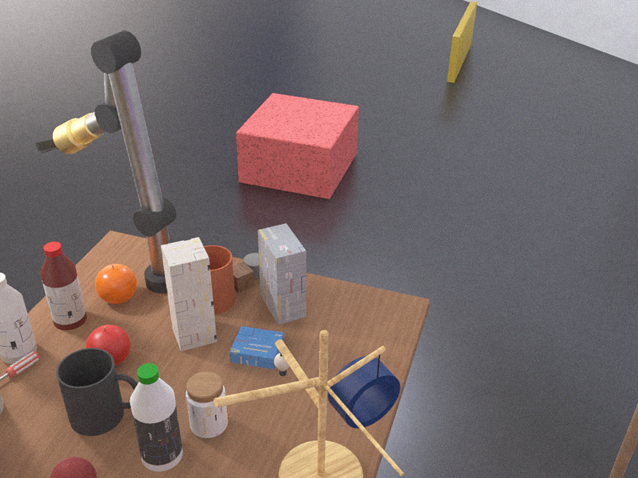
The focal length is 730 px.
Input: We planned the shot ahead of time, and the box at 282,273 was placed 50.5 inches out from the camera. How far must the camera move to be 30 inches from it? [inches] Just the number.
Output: 20.5
